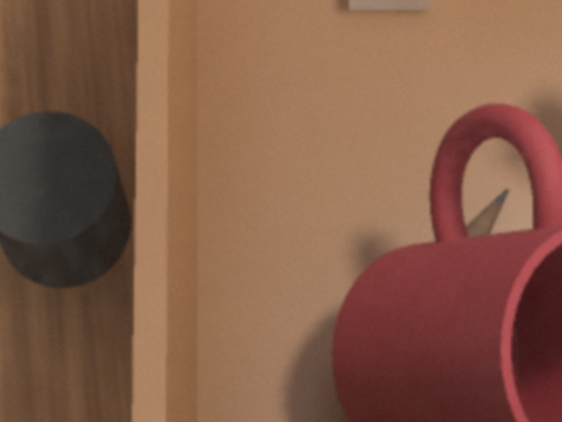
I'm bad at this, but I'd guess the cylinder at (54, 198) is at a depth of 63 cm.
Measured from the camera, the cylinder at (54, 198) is 48.6 cm away.
